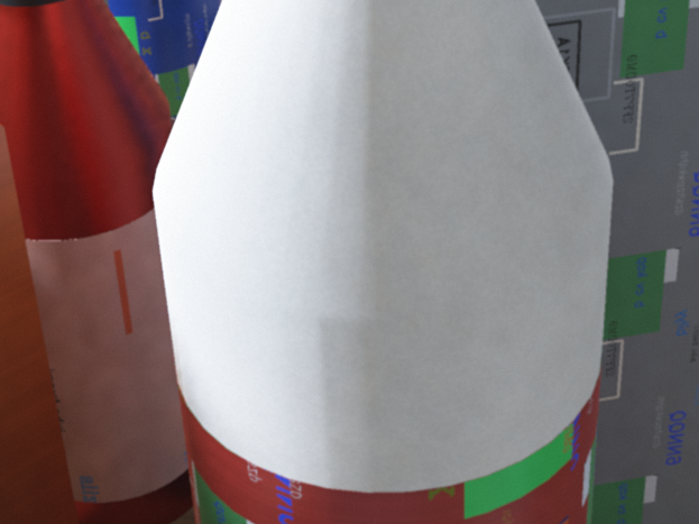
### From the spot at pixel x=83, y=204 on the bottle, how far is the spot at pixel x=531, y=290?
17.5 centimetres

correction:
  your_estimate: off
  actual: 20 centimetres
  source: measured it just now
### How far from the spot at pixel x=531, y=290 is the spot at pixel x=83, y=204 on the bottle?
20 centimetres

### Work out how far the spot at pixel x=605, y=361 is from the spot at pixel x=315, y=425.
13.9 centimetres

